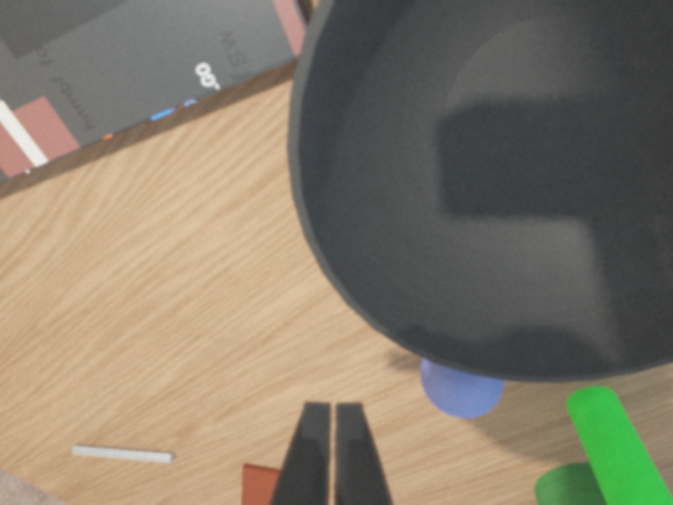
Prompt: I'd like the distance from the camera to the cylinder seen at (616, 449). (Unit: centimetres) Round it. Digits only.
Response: 19

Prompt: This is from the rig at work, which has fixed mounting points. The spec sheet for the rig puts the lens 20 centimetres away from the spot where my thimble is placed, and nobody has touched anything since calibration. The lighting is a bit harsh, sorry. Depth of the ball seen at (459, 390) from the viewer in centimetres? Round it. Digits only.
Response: 18

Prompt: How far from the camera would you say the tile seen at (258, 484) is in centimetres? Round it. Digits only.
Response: 30

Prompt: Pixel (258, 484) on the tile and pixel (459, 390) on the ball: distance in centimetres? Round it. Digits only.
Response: 19

